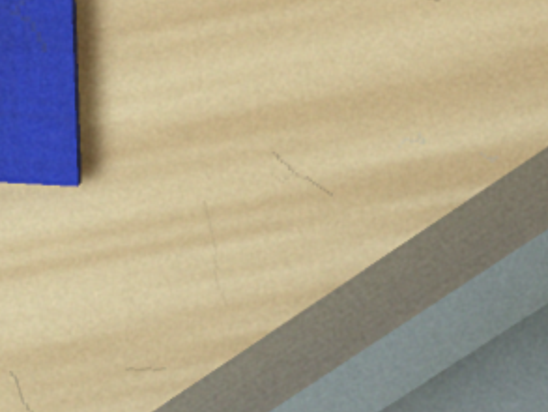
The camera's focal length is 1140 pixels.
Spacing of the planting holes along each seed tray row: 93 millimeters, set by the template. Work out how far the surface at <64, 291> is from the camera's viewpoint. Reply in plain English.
It's about 133 millimeters away.
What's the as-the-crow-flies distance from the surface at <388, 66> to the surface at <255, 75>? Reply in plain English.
Estimated: 14 millimeters.
